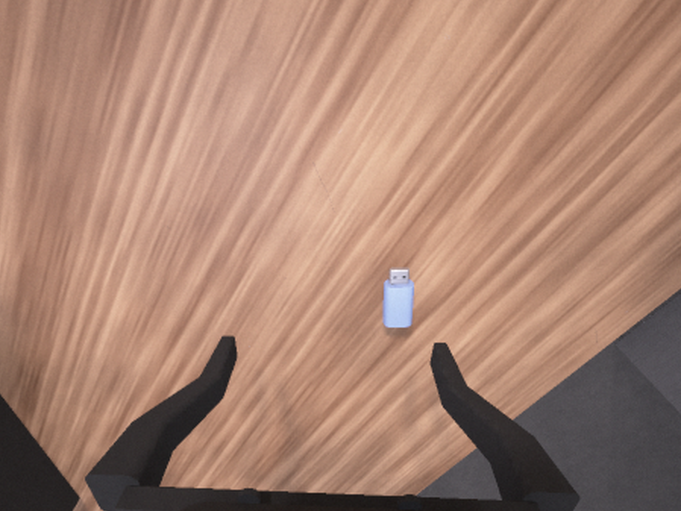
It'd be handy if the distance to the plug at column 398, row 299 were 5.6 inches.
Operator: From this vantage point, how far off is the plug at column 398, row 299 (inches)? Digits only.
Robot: 6.3
